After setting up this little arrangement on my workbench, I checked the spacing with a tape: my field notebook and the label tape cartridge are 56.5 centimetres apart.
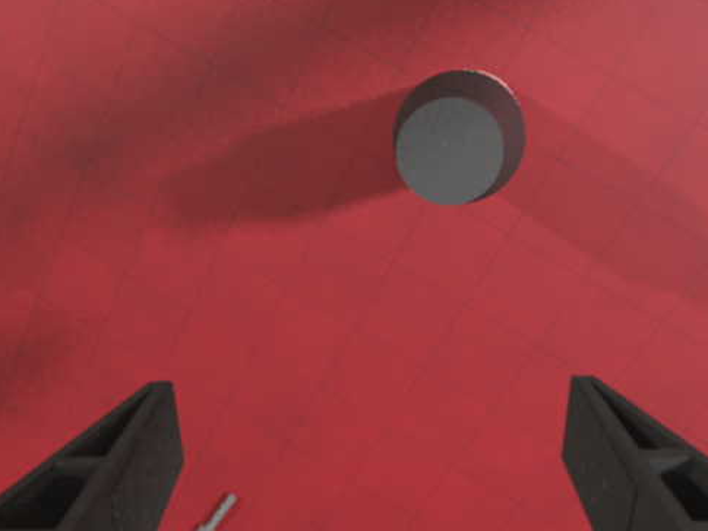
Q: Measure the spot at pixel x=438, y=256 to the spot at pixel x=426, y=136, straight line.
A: approx 15.1 centimetres
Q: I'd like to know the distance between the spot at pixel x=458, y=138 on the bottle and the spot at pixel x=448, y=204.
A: Somewhere around 1.9 centimetres.
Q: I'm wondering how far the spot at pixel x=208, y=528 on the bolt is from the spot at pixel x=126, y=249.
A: They're about 17.9 centimetres apart.
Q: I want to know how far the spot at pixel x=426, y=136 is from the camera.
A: Depth: 17.9 centimetres.
